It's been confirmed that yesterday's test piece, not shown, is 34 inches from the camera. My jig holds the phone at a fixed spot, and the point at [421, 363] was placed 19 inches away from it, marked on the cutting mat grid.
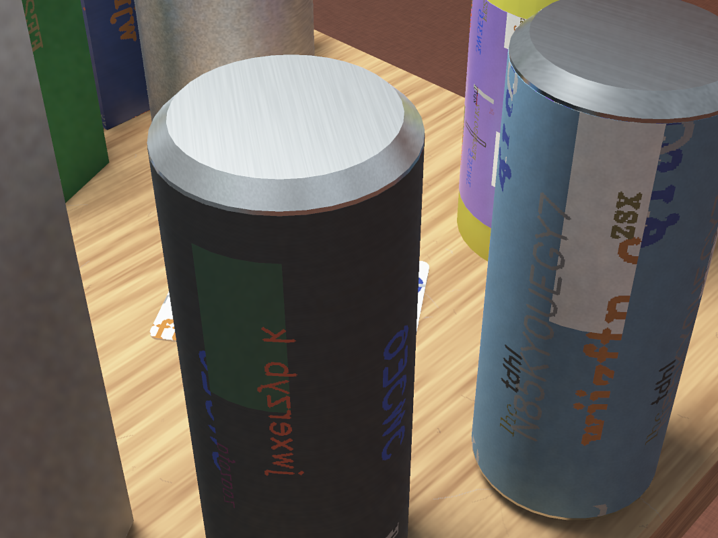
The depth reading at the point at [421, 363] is 19 inches.
